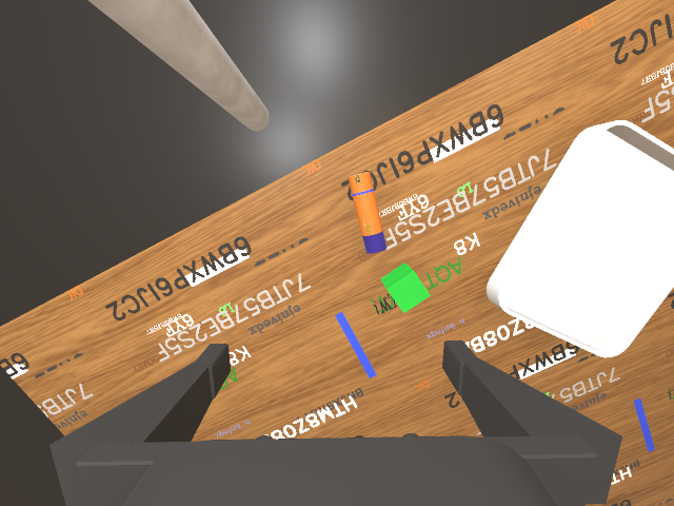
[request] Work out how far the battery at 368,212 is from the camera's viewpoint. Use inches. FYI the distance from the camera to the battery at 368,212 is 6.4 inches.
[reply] 6.4 inches
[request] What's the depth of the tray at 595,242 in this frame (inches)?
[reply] Approximately 7.3 inches
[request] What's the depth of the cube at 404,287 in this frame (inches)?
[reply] Approximately 6.6 inches
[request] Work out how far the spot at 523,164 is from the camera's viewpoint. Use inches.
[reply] Approximately 6.8 inches
